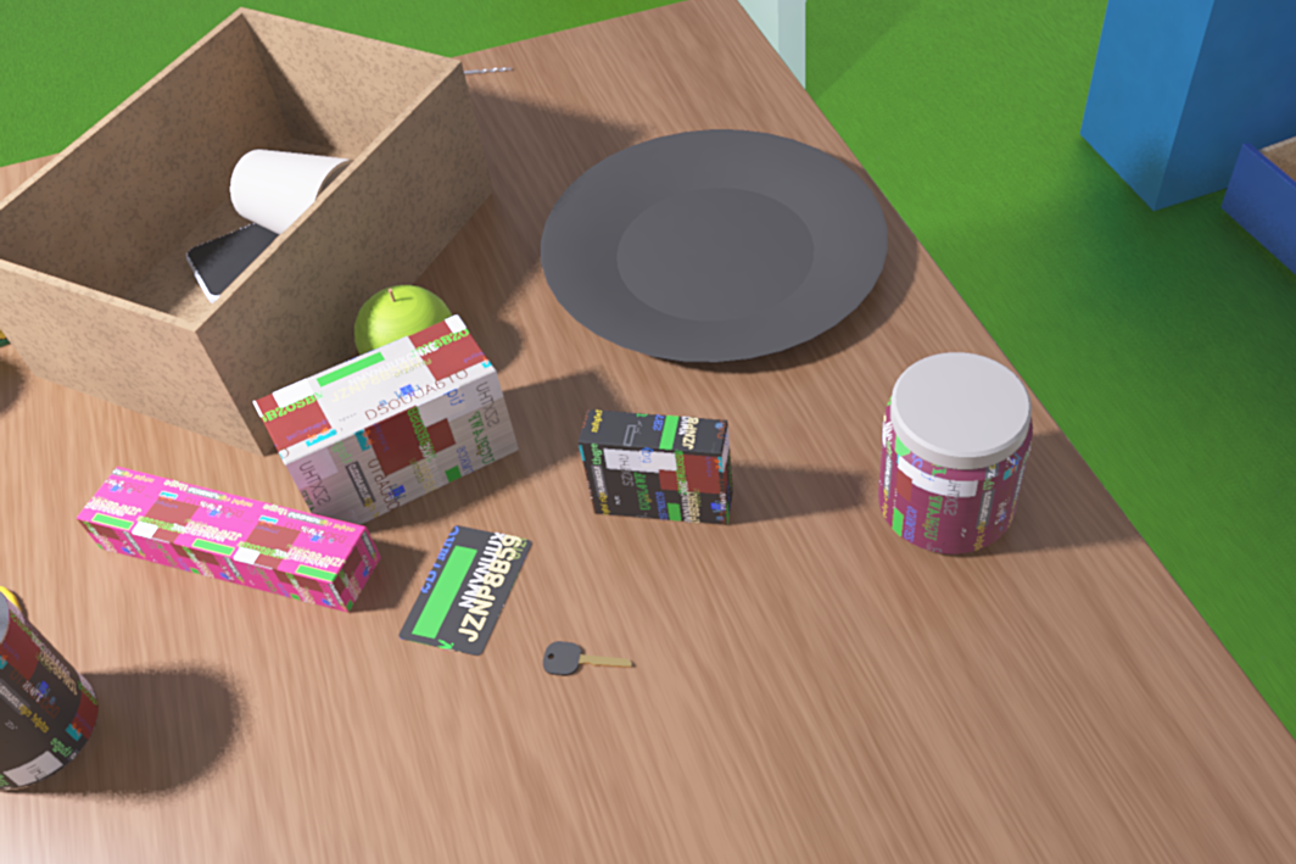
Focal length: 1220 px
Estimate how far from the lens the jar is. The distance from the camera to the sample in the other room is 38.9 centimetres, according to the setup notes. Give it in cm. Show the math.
Actual span ≈ 8.4 cm
Endpoints: (882, 444), (1026, 462)
Span in the image = √((1026 − 882)² + (462 − 444)²) = 145 px
Distance from the camera = focal length × actual span / span in the image = 1220 × 8.4 / 145 = 70.7 cm
